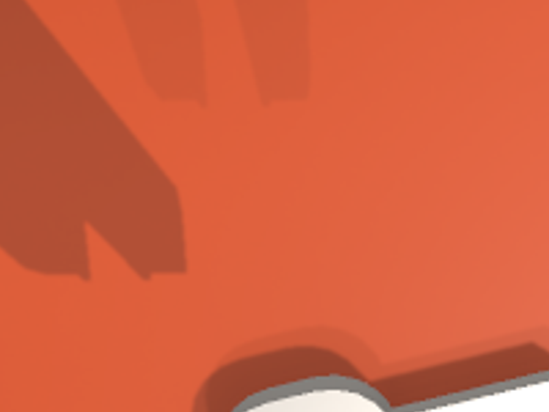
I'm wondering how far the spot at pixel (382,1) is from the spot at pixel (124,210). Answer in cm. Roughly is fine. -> ~4 cm
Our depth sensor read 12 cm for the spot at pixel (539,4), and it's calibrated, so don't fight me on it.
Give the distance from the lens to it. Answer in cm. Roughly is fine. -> 12 cm
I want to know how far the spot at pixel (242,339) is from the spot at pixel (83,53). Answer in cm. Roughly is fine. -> ~4 cm
